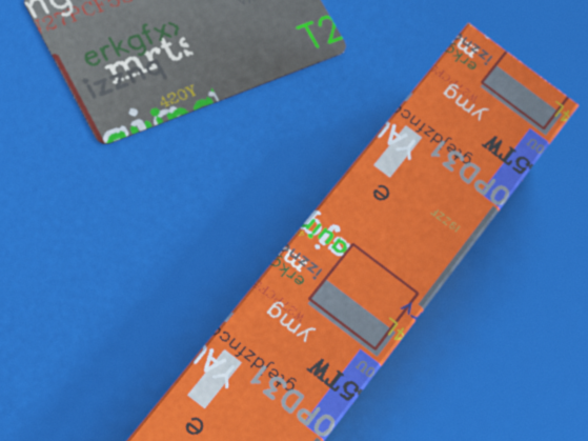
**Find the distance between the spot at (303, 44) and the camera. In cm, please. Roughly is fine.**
Approx. 64 centimetres

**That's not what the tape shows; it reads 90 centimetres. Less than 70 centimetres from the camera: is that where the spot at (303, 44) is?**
Nope

